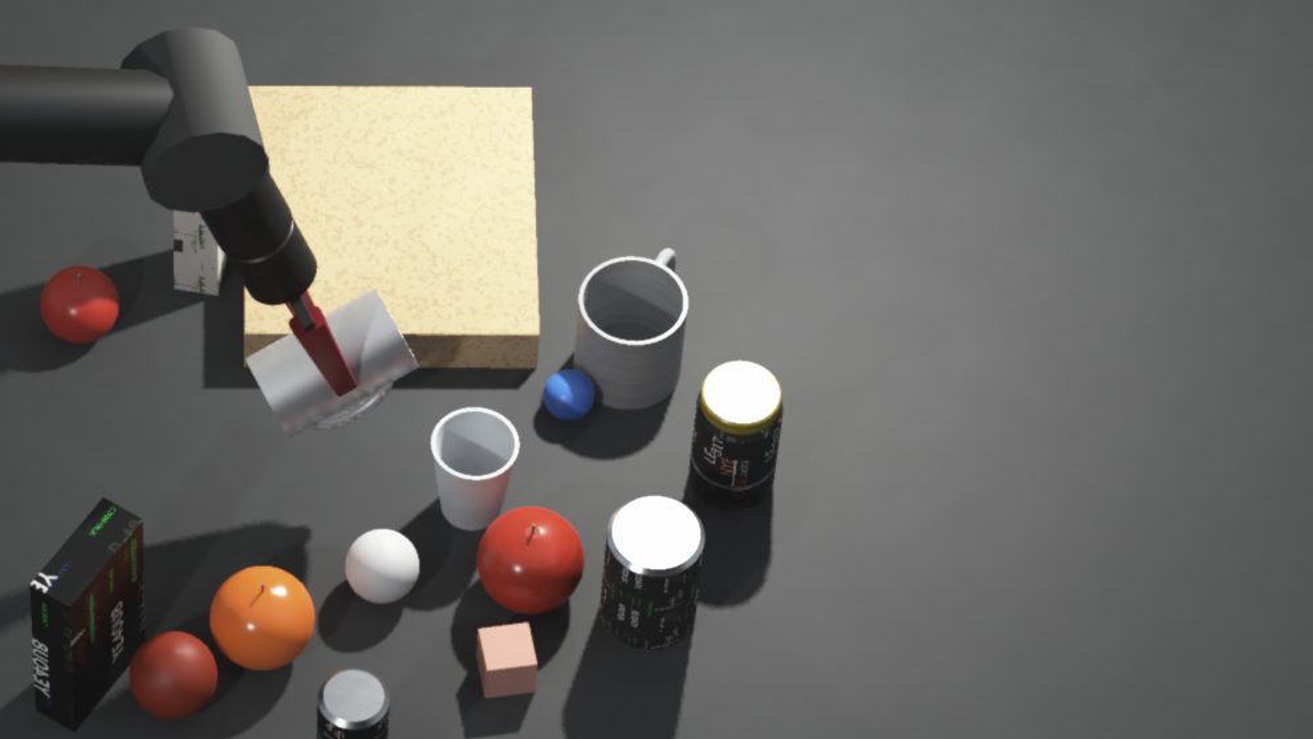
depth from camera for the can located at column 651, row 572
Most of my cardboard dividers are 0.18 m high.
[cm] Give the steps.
Physical size ≈ 12.4 cm
Edge pixels: (644, 650), (659, 496)
Size in the image = √((659 − 644)² + (650 − 496)²) = 155 px
Focal length ≈ 5990 px
Distance from the camera = focal length × physical size ÷ size in the image = 5990 × 12.4 ÷ 155 = 479.2 cm
